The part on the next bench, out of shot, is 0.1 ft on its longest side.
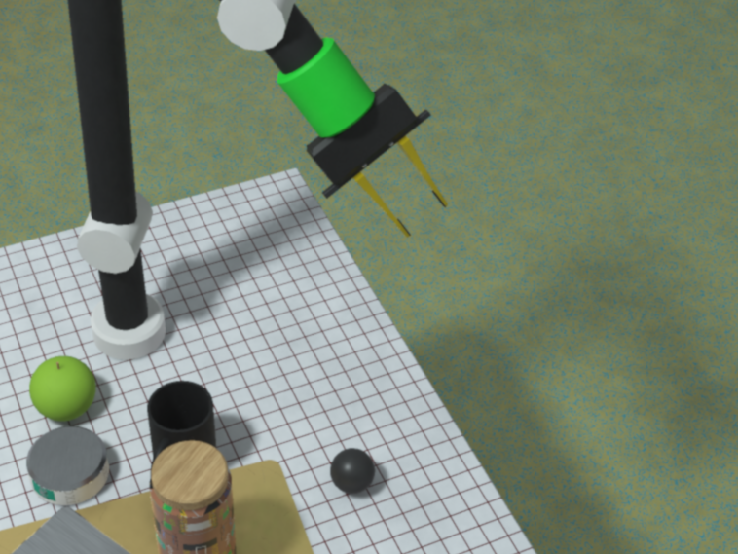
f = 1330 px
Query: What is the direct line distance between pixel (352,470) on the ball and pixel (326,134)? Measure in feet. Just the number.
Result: 1.2
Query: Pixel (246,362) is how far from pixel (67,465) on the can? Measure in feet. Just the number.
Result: 0.8
